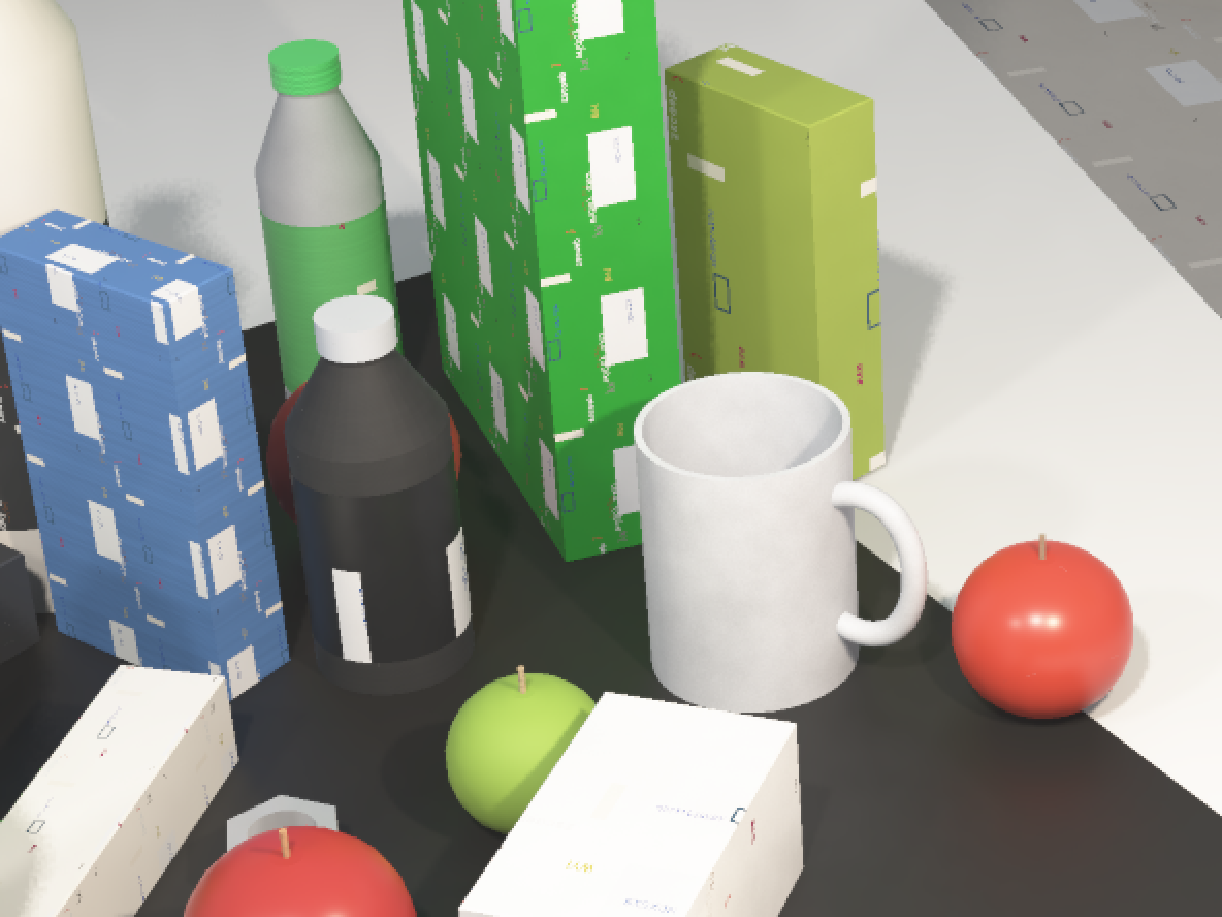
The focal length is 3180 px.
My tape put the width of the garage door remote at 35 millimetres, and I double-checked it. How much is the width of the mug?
105 millimetres
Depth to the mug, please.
1186 millimetres
